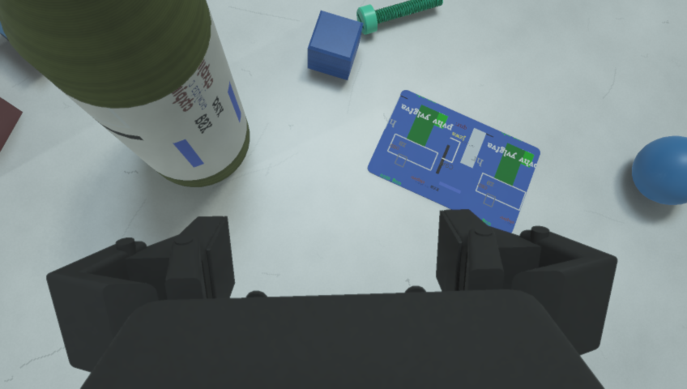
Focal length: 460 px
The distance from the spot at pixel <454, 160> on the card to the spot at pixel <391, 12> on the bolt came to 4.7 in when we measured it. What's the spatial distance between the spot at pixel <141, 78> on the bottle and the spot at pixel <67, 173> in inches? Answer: 7.2 in.
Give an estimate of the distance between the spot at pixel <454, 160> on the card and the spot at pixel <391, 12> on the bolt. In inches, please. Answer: 4.7 in.
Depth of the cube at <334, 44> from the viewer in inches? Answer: 12.4 in.
